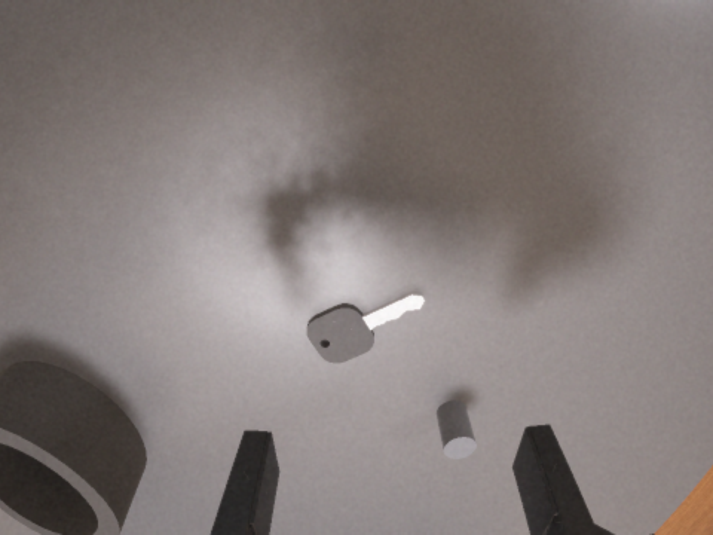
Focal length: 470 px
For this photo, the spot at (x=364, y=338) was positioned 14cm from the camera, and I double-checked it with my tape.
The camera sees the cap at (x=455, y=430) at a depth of 14cm.
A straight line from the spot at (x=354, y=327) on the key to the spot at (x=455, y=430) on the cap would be 5cm long.
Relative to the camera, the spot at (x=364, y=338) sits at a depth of 14cm.
